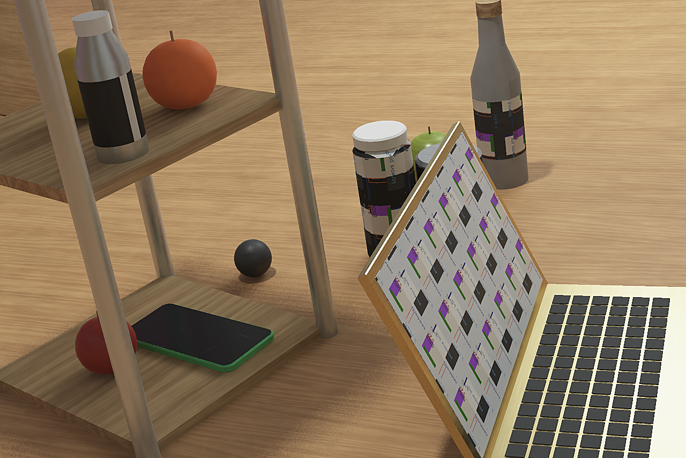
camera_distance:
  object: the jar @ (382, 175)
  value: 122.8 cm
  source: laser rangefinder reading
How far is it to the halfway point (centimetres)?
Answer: 61.4
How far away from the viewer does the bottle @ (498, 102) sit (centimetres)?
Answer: 137.3
